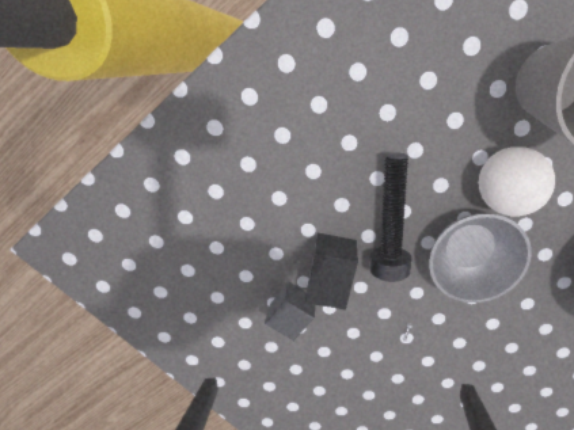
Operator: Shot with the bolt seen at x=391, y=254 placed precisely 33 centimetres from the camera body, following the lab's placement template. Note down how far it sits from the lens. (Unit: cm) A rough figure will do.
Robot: 33 centimetres.
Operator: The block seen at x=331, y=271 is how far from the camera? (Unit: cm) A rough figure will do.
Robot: 33 centimetres.
